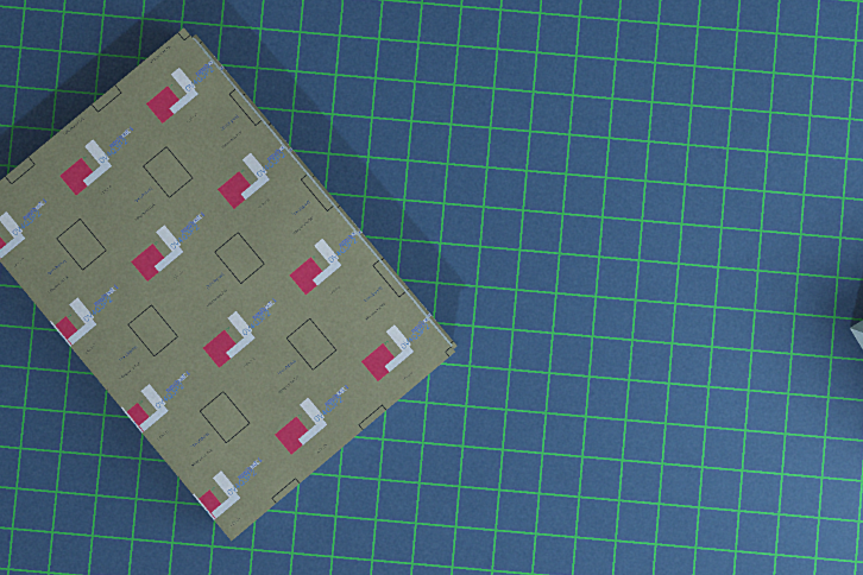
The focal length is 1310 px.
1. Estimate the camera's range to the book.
approximately 63cm
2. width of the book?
approximately 14.2cm
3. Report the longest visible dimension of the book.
approximately 20.4cm
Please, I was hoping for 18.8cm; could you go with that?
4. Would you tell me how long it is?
approximately 20.4cm
